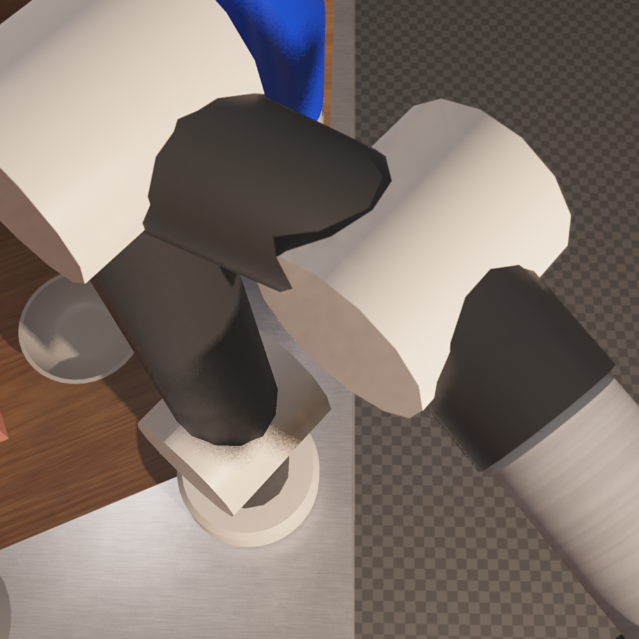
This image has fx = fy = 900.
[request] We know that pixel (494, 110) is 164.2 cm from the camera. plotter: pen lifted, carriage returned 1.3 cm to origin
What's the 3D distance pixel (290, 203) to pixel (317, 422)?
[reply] roughly 24.5 cm
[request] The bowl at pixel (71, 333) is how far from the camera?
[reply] roughly 66.5 cm
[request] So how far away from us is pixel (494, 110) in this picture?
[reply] 164.2 cm
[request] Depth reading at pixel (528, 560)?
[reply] roughly 132.2 cm
